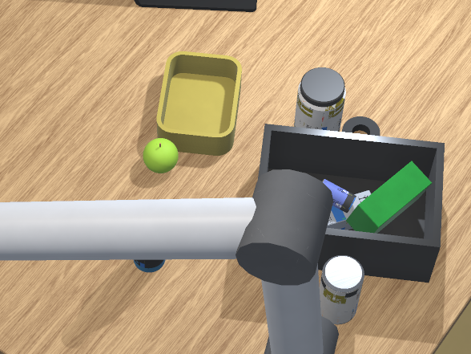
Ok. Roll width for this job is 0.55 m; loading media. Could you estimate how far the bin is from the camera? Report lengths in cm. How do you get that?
Actual size ~ 13.9 cm
Edge pixels: (160, 98), (237, 108)
Apparent size = sqrt((237 - 160)**2 + (108 - 98)**2) = 78 px
Focal length ~ 1340 px
Distance = focal length * actual size / apparent size = 1340 * 13.9 / 78 = 238.8 cm
